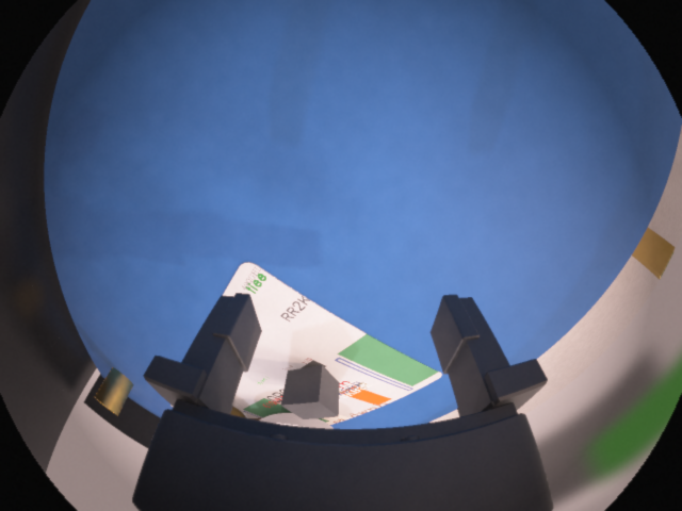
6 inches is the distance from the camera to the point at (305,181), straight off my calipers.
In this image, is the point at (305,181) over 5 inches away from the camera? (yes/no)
Yes
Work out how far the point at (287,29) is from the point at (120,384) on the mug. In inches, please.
36 inches
